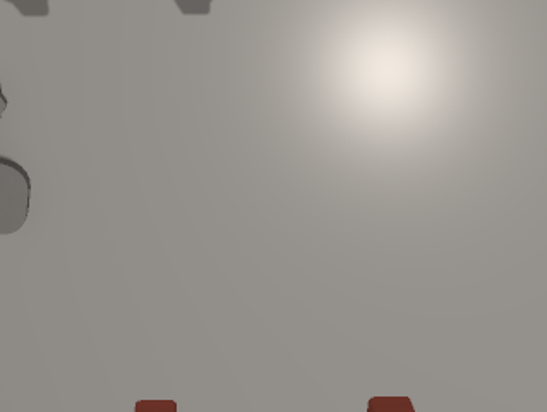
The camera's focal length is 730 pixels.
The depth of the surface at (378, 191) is 0.179 m.
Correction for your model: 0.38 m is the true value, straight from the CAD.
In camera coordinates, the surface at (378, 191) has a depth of 0.38 m.
